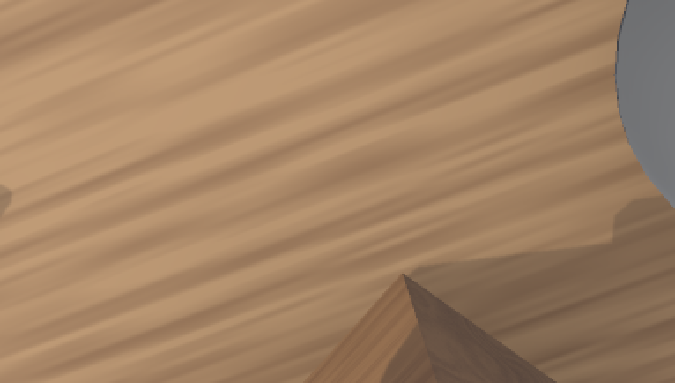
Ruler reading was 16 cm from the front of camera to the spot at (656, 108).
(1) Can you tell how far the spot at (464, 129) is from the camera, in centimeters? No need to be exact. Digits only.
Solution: 18
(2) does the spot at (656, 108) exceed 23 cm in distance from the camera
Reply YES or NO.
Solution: NO
